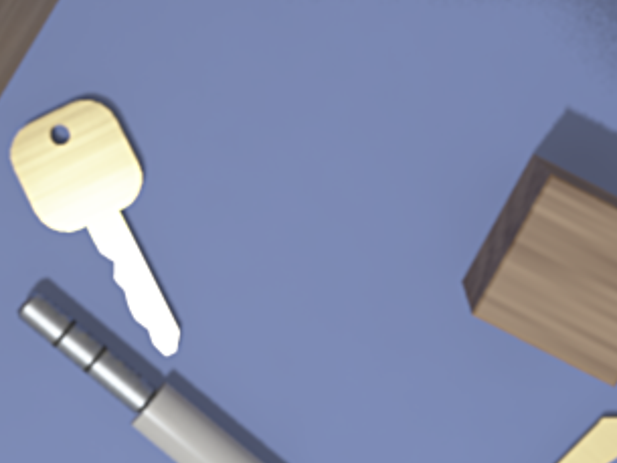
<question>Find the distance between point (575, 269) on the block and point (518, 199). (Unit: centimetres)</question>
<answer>As the crow flies, point (575, 269) on the block to point (518, 199) is 2 centimetres.</answer>
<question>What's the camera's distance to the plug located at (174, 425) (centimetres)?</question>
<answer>The plug located at (174, 425) has a depth from the camera of 27.8 centimetres.</answer>
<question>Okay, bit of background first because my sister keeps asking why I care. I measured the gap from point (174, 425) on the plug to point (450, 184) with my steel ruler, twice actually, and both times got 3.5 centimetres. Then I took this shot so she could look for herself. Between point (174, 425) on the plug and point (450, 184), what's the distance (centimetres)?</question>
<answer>The segment joining point (174, 425) on the plug and point (450, 184) has a length of 3.5 centimetres.</answer>
